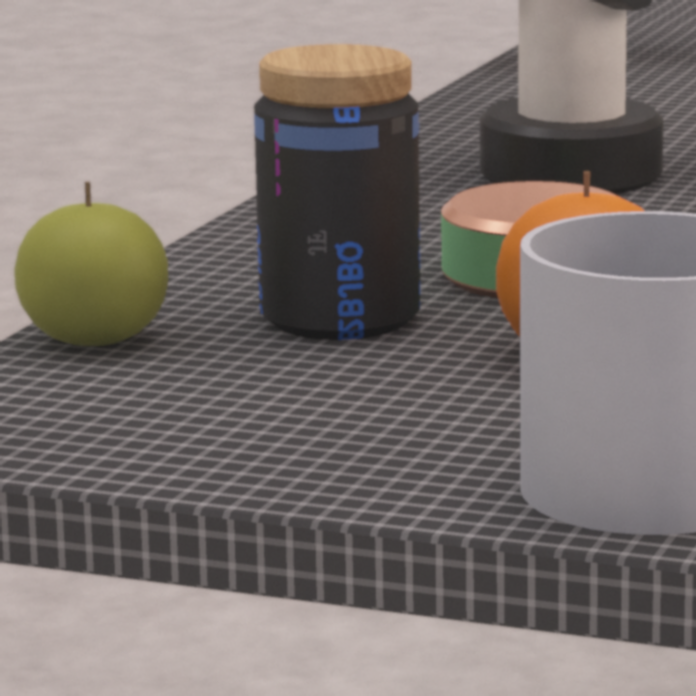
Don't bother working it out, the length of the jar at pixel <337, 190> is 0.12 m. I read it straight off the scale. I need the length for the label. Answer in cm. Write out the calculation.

Real size = 12.0 cm (as stated)
So the length is 12.0 cm.
